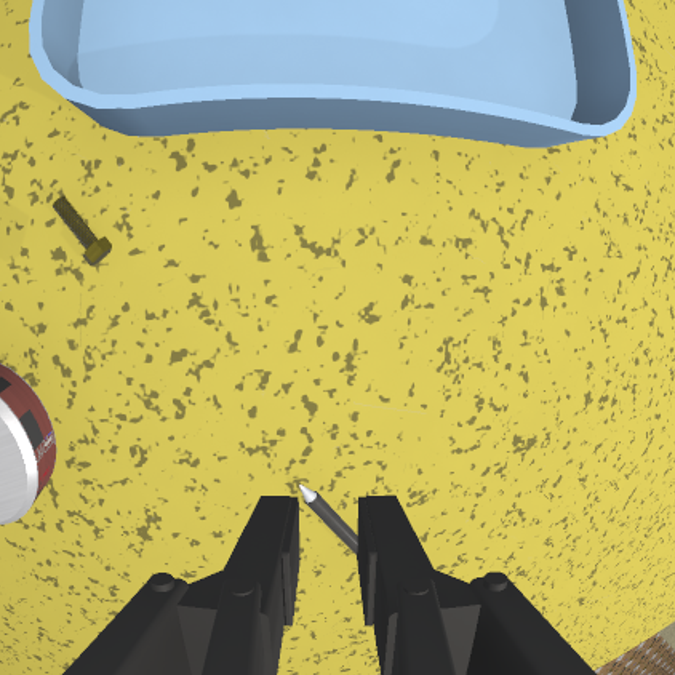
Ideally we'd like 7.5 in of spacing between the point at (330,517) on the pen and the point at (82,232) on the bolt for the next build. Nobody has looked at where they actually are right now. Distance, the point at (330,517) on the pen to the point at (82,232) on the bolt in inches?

approx. 7.6 in

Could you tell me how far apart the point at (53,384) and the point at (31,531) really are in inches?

approx. 4.1 in

